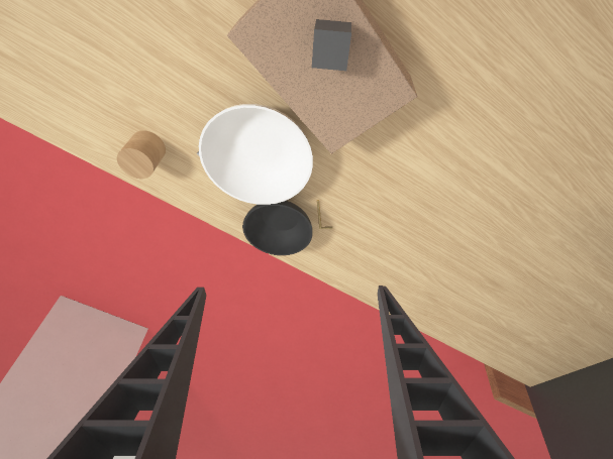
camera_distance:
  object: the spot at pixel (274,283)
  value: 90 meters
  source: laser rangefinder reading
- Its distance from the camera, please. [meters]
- That 90 meters doesn't fit this picture. I'd estimate 1.906 meters.
